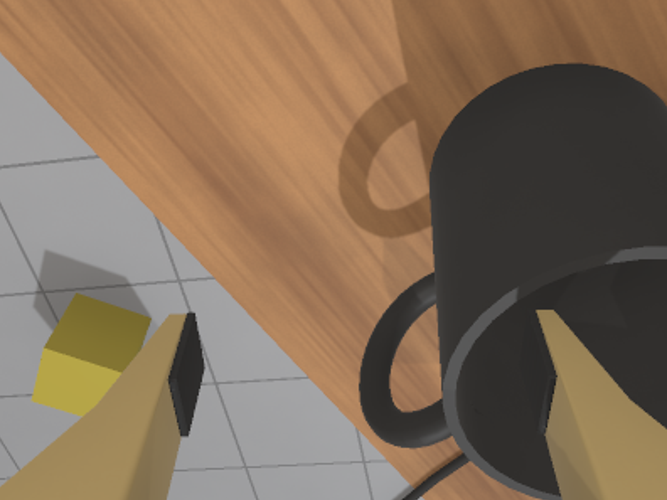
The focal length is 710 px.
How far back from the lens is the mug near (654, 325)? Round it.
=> 0.22 m
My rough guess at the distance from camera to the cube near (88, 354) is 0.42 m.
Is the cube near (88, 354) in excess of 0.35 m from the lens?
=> No
